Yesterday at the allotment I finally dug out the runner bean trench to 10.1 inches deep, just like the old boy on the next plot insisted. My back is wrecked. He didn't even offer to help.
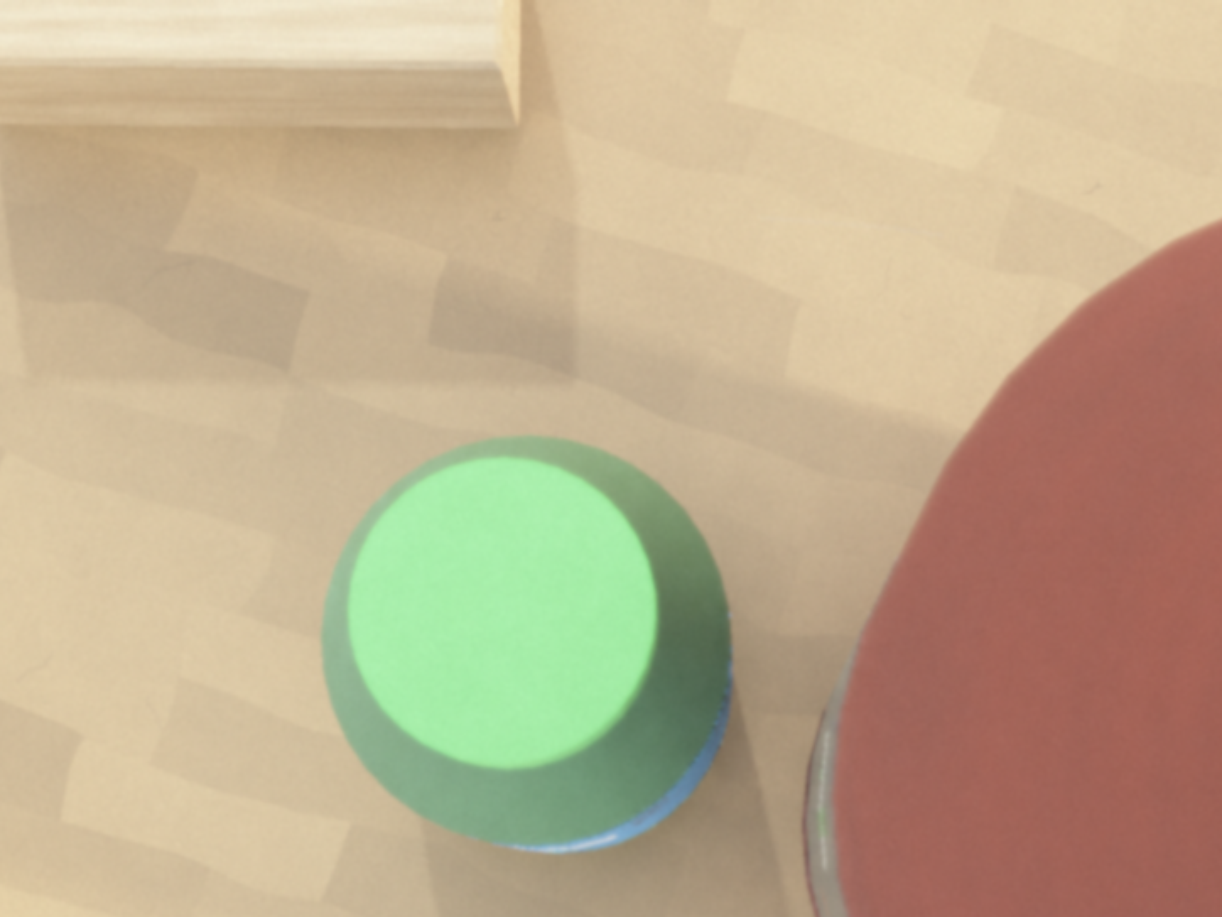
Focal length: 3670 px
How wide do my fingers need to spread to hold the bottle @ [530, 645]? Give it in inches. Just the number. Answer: 1.7
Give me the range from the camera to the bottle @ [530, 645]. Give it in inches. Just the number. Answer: 14.1
